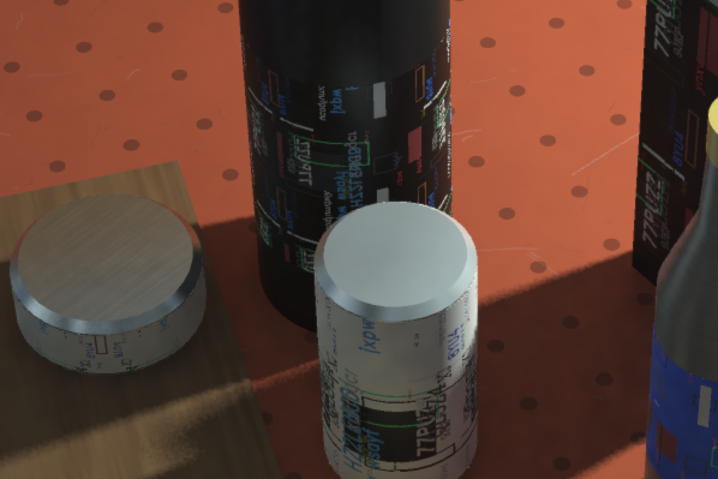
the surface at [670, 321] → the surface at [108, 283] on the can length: 278 millimetres
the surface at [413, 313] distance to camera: 1219 millimetres
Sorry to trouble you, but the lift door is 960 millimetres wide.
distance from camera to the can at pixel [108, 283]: 1346 millimetres
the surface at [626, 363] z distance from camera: 1356 millimetres
